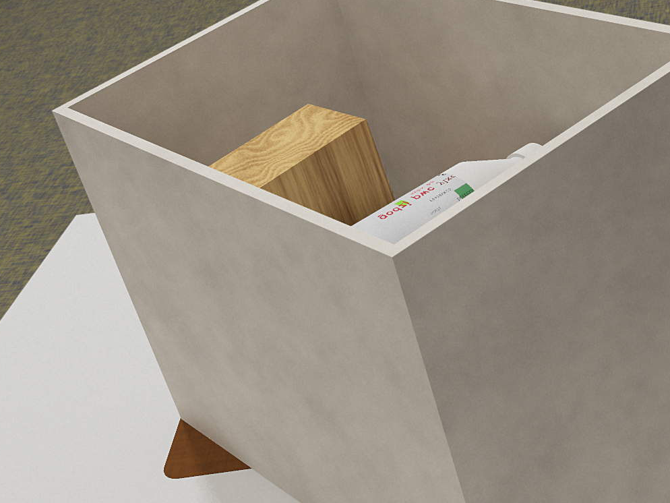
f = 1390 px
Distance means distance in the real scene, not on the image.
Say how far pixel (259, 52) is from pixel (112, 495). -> around 277 mm
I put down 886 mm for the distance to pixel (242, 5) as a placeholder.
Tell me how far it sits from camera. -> around 3329 mm
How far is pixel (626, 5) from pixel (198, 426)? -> around 2066 mm
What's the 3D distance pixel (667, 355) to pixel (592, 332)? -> around 59 mm
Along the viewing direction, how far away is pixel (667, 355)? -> around 659 mm
